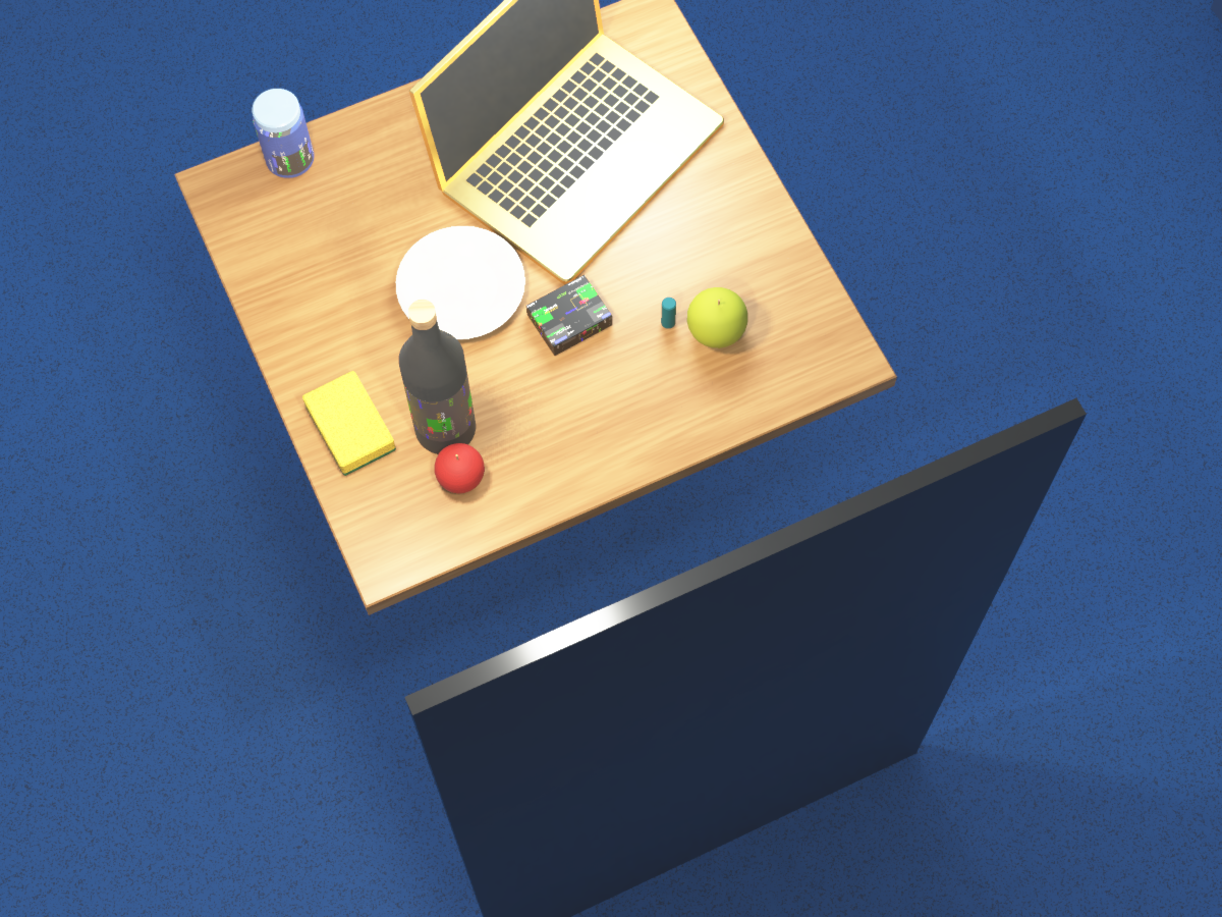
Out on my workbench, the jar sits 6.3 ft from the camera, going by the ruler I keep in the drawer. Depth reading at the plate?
6.4 ft
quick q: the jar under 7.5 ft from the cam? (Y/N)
Y
